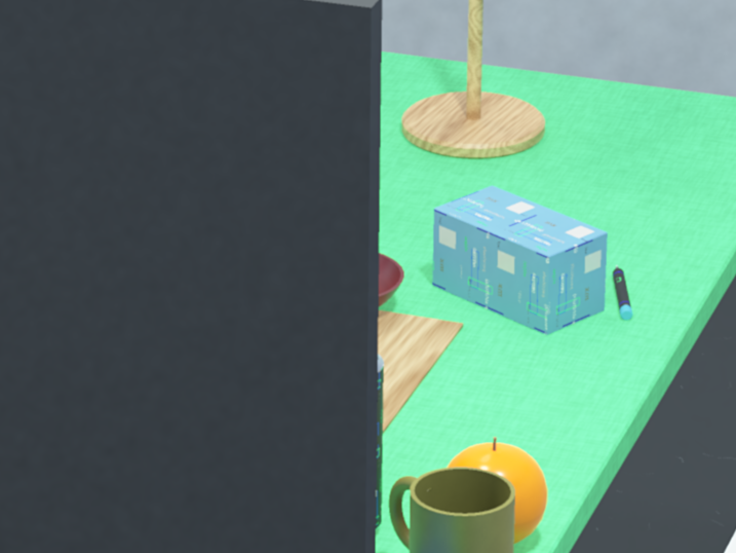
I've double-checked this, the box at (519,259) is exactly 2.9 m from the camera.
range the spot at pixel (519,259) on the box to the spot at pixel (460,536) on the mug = 0.4 m
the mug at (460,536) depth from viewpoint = 2.5 m
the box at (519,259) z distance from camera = 2.9 m
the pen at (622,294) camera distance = 2.9 m
